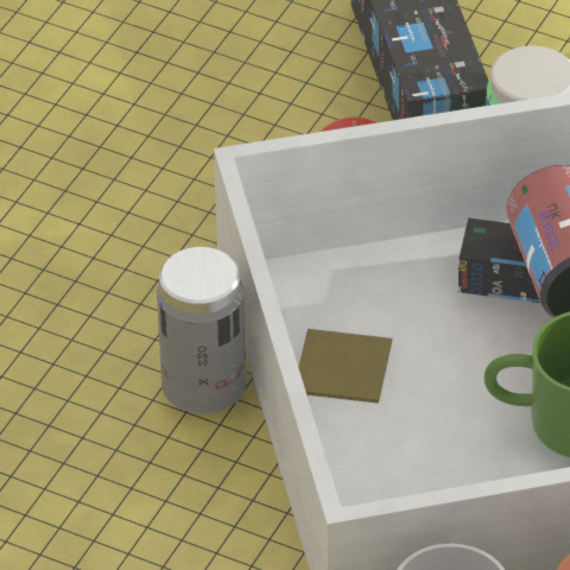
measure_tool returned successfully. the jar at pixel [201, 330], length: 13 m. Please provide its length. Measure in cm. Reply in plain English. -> 13 m can't be right. It looks like about 13 centimetres.
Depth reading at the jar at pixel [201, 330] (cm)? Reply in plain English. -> Its depth is about 286 centimetres.
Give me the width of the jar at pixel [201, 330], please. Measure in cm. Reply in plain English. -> It's about 6 centimetres across.
